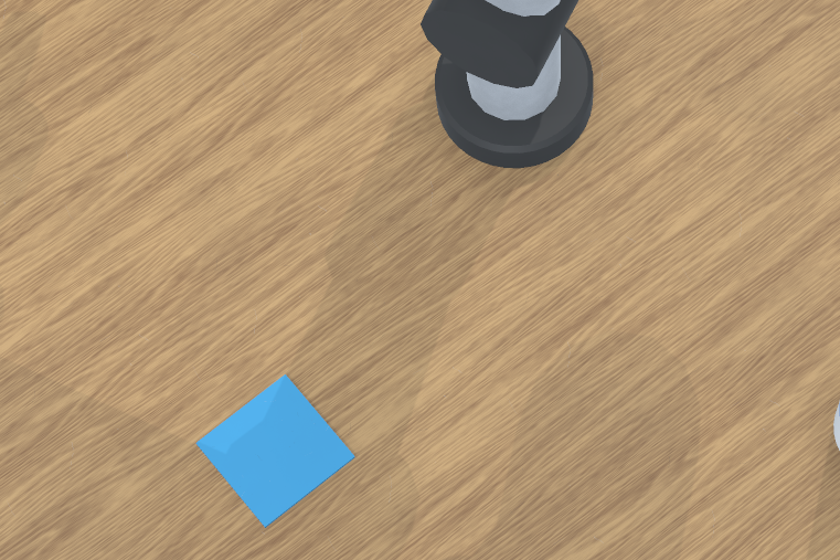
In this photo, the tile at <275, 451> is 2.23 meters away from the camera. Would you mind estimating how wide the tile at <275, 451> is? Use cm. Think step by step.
Distance from the camera = 223.0 cm (from the question)
Edge pixels: (231, 484), (319, 415)
Span in pixels = √((319 − 231)² + (484 − 415)²) = 112 px
Focal length ≈ 2490 px
Physical span = distance from the camera × span in pixels ÷ focal length = 223.0 × 112 ÷ 2490 = 10.0 cm
